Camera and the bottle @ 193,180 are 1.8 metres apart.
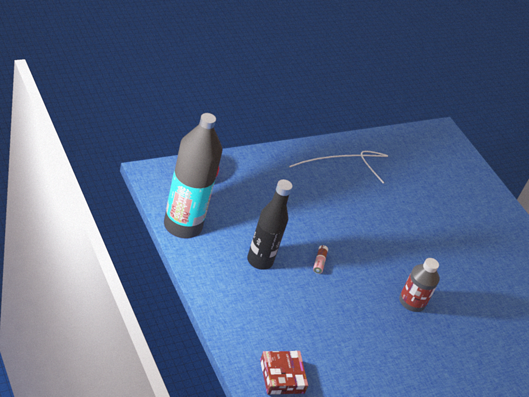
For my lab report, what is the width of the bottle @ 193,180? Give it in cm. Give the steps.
Depth = 180.0 cm (given)
Opposite edges: (174, 171), (214, 180)
Size in pixels = sqrt((214 - 174)^2 + (180 - 171)^2) = 41 px
Focal length ≈ 960 px
True size = depth * size in pixels / focal length = 180.0 * 41 / 960 = 7.7 cm
